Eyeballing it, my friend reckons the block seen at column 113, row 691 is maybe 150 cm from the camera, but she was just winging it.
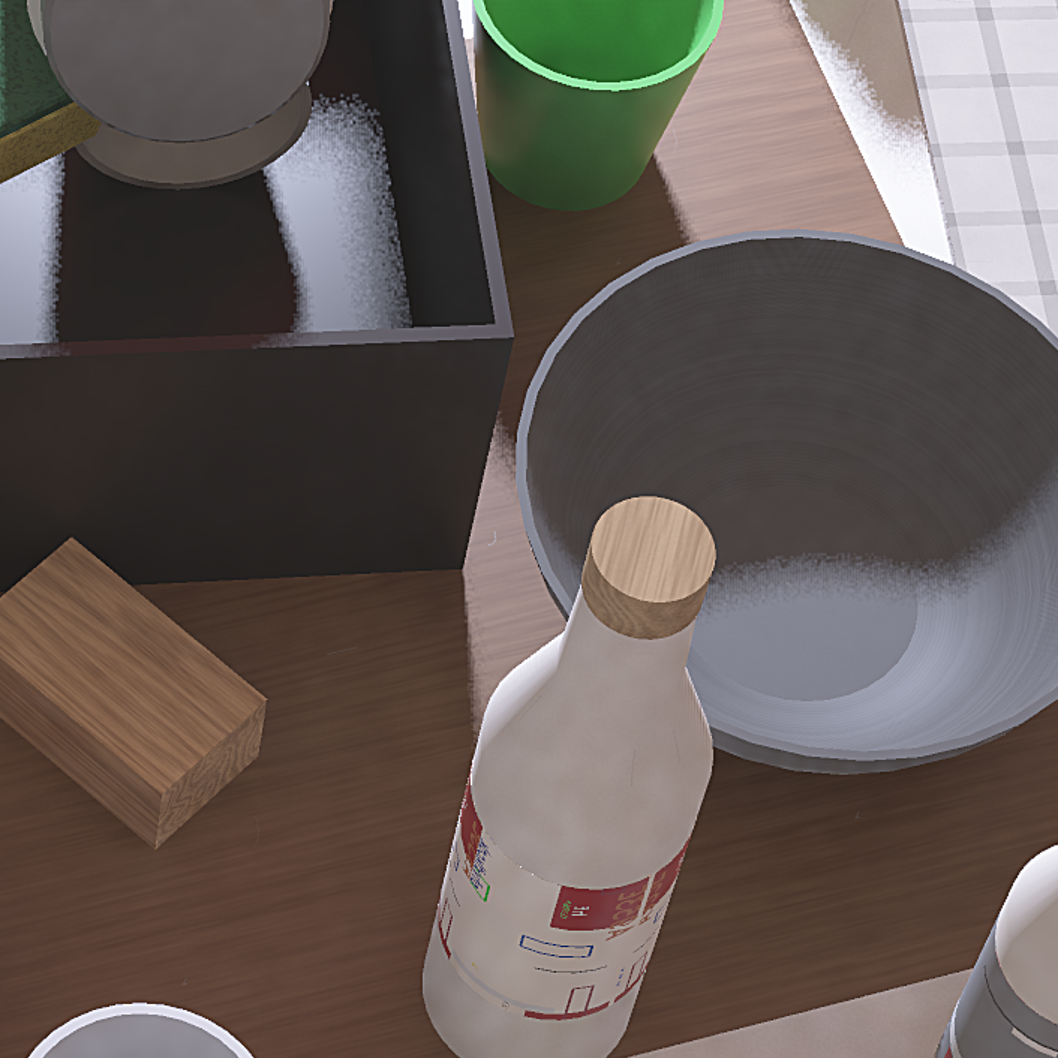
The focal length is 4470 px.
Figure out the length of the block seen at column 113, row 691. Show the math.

Depth ≈ 127.6 cm
Opposite edges: (2, 596), (224, 786)
Size in pixels = √((224 - 2)² + (786 - 596)²) = 292 px
True size = depth · size in pixels / focal length = 127.6 · 292 / 4470 = 8.3 cm
